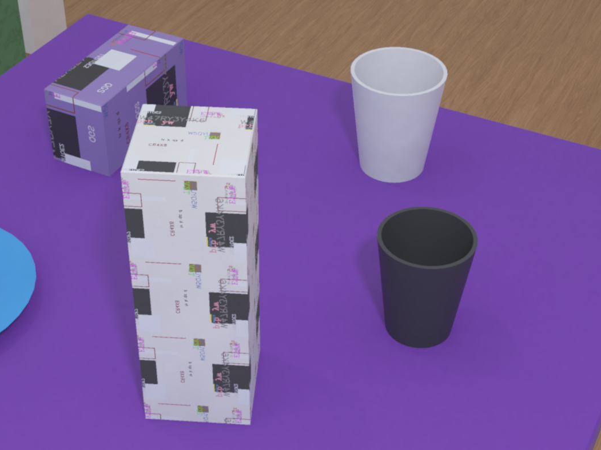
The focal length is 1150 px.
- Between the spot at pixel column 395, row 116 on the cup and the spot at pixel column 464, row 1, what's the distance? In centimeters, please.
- About 186.2 centimetres.
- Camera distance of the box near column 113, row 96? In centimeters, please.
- About 96.4 centimetres.
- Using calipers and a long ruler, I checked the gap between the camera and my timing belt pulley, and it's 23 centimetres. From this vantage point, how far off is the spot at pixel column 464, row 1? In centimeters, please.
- About 272.7 centimetres.
